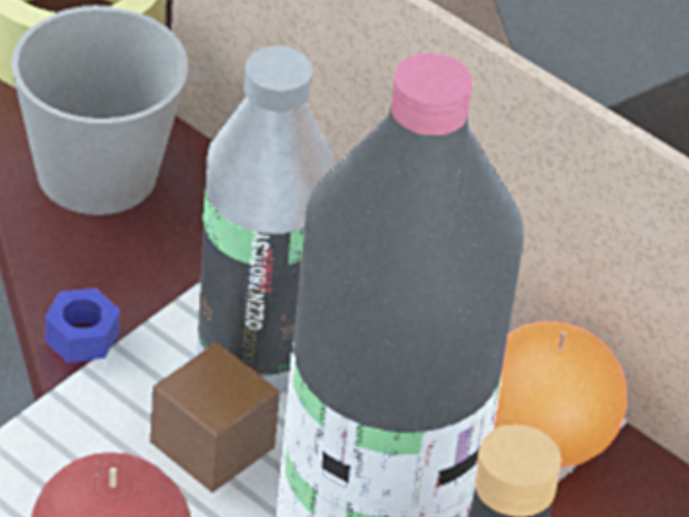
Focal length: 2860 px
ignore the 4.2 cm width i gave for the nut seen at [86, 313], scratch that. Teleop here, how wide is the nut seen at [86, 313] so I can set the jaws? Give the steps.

Distance ≈ 140.7 cm
Edges: (45, 325), (118, 325)
Apparent size = 118 - 45 = 73 px
True size = distance · apparent size / focal length = 140.7 · 73 / 2860 = 3.6 cm
